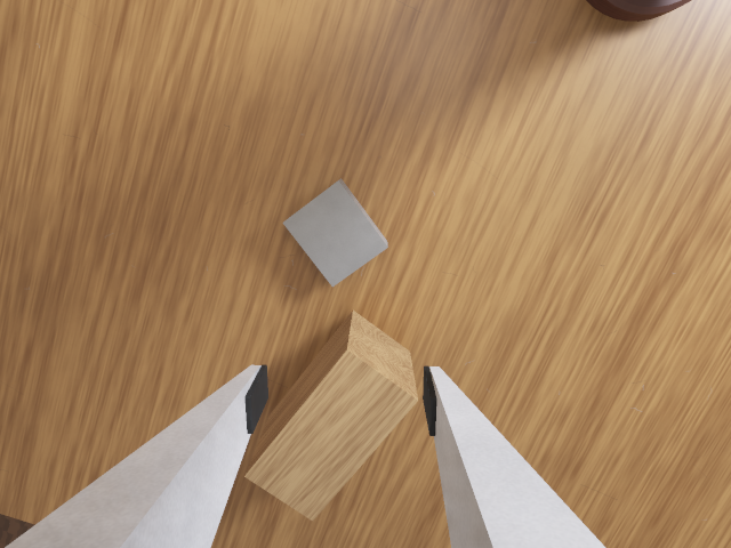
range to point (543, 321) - 14 inches
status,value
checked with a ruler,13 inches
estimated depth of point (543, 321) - 13 inches
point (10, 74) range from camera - 12 inches
